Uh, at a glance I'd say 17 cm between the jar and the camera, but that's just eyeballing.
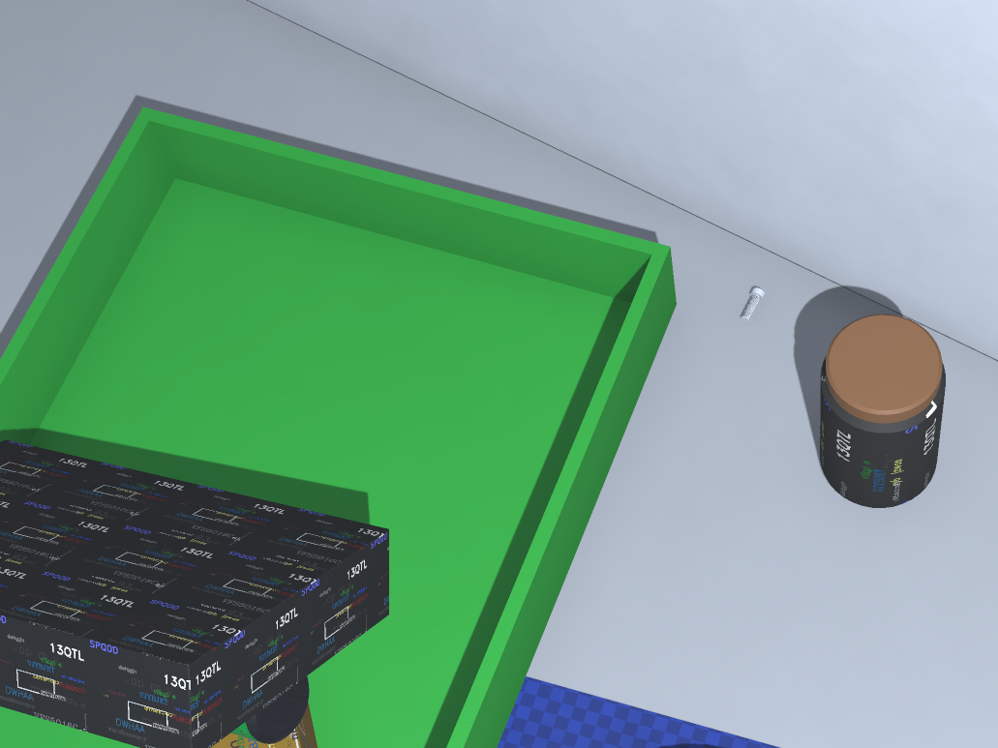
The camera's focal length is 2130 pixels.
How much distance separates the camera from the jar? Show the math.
Actual size ≈ 7.5 cm
Endpoints: (820, 411), (942, 411)
Size in pixels = 942 - 820 = 122 px
Distance = focal length * actual size / size in pixels = 2130 * 7.5 / 122 = 130.9 cm
